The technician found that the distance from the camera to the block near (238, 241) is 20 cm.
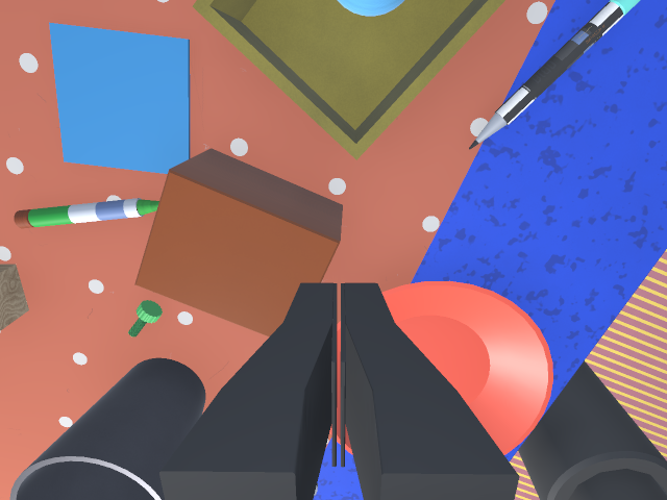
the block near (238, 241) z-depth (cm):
20
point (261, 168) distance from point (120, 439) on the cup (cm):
15.6
